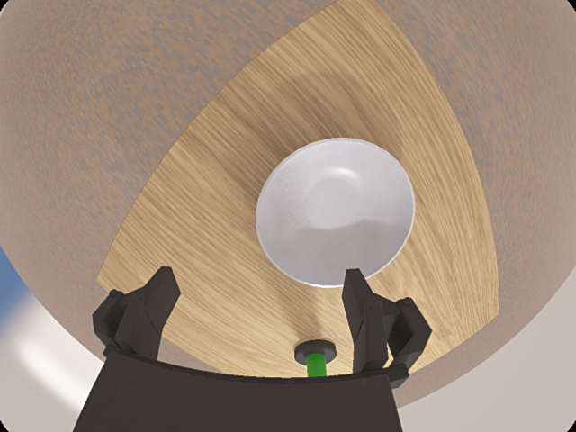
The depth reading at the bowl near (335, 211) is 273 mm.
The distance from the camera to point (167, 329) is 403 mm.
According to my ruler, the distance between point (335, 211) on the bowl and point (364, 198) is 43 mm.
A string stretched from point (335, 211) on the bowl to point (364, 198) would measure 43 mm.
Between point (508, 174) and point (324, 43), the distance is 1579 mm.
